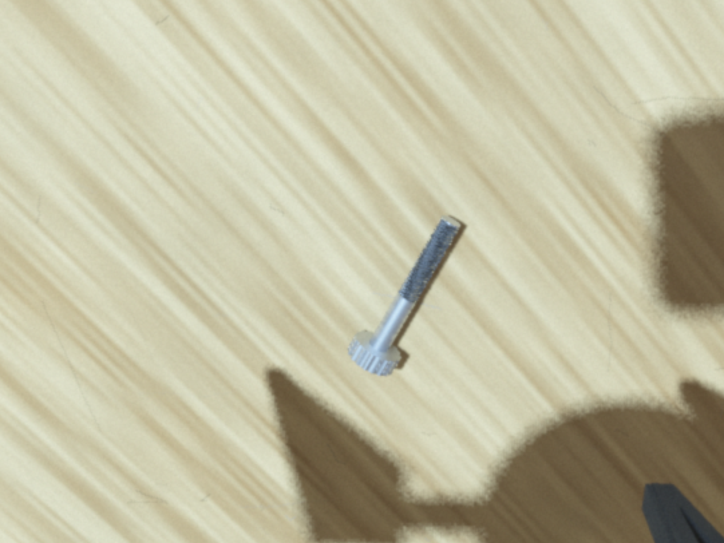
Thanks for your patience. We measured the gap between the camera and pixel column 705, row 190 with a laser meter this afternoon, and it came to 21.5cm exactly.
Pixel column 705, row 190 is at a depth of 21.5cm.
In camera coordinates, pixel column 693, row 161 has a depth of 21.3cm.
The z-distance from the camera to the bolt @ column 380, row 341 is 22.3cm.
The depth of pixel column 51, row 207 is 22.4cm.
